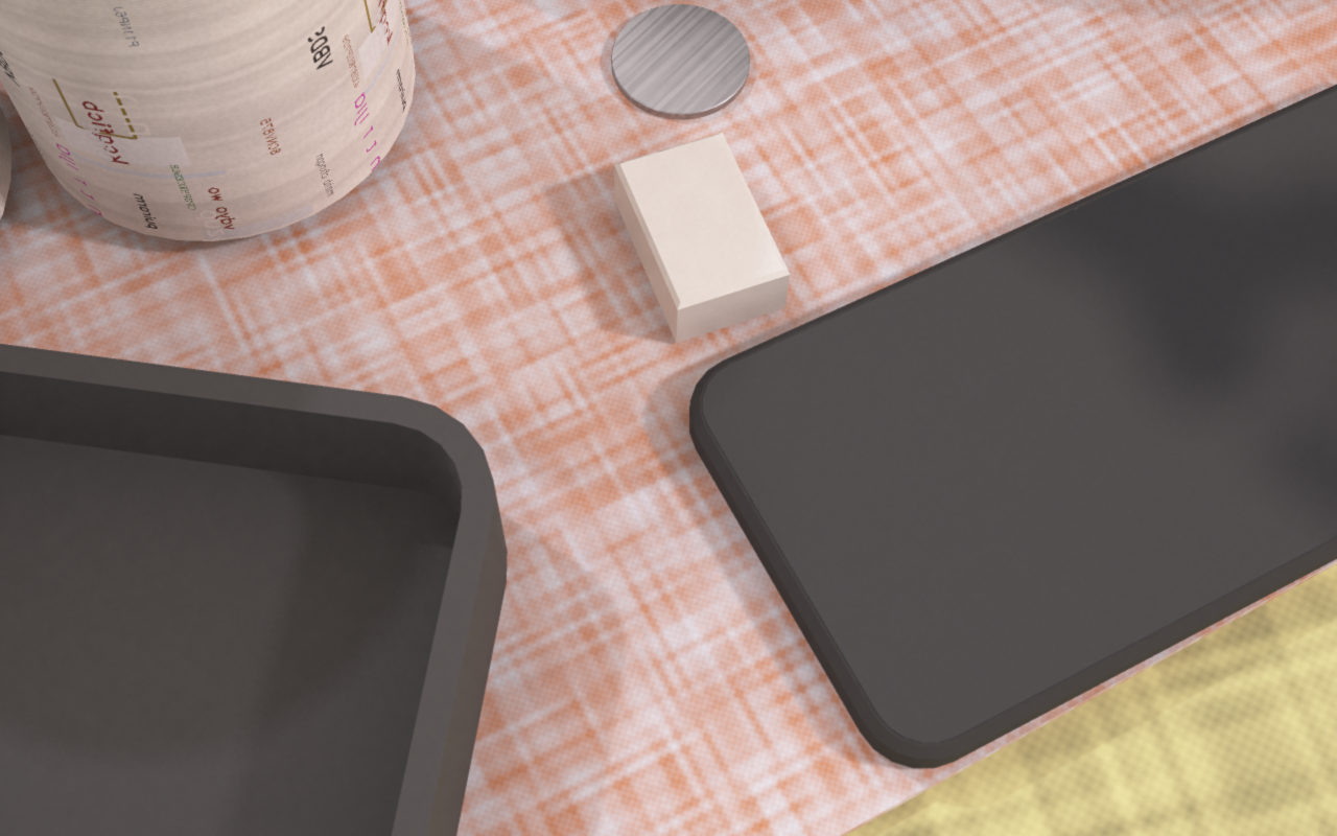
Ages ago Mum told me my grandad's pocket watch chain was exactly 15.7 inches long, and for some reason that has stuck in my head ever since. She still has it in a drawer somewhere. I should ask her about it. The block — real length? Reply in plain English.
About 1.3 inches.

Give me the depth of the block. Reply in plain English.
Its depth is about 10.5 inches.

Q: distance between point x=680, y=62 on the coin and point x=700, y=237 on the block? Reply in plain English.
About 1.8 inches apart.

